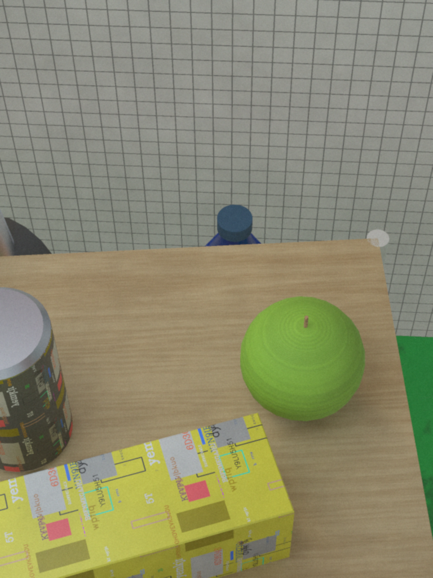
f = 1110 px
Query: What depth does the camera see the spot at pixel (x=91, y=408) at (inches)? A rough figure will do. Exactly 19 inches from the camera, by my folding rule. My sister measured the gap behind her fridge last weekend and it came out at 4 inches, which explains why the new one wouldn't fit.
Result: 19 inches
